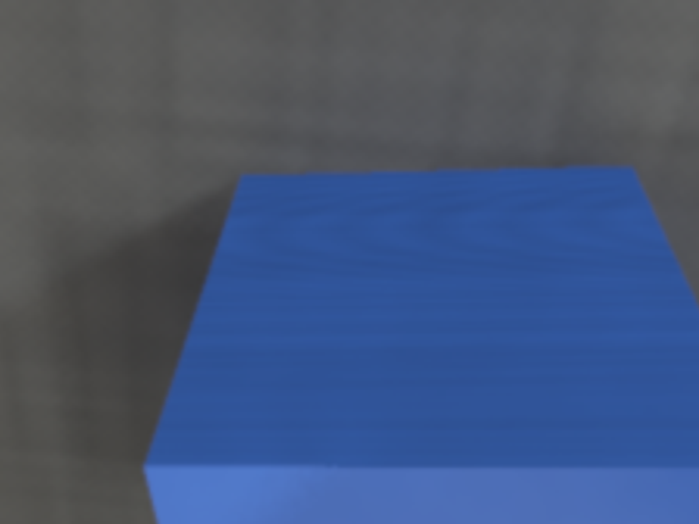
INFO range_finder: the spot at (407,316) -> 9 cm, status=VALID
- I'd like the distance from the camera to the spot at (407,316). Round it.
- 9 cm
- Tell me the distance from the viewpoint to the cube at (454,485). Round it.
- 7 cm
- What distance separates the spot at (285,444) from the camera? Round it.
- 8 cm
